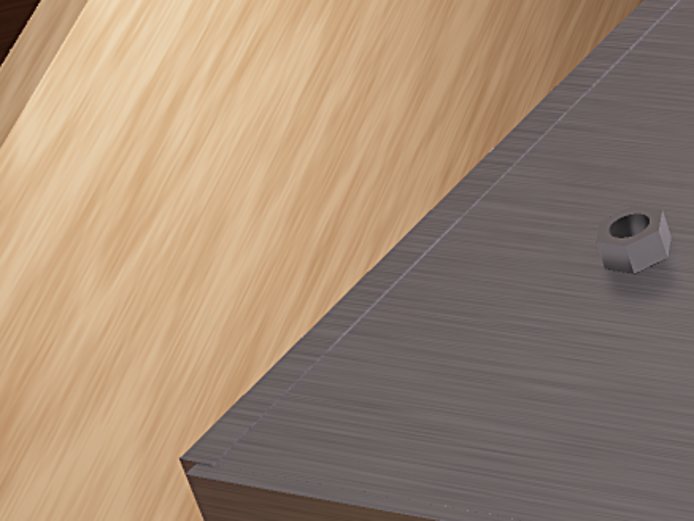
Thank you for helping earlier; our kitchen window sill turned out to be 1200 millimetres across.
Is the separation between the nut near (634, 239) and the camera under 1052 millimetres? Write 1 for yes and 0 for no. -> 1
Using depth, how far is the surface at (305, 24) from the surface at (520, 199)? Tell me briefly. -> Roughly 810 millimetres.
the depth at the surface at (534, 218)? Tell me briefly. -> Approximately 891 millimetres.
